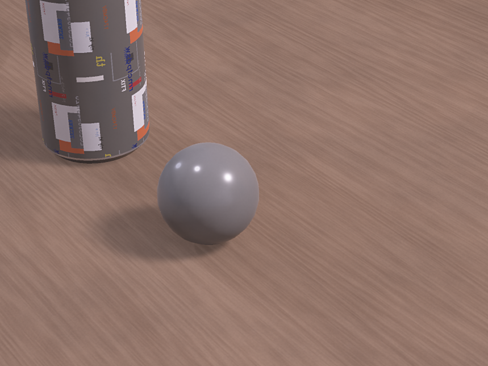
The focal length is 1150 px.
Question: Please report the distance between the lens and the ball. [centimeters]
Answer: 46.1 centimetres

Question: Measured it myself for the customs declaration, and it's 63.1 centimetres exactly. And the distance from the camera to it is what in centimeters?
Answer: 63.1 centimetres

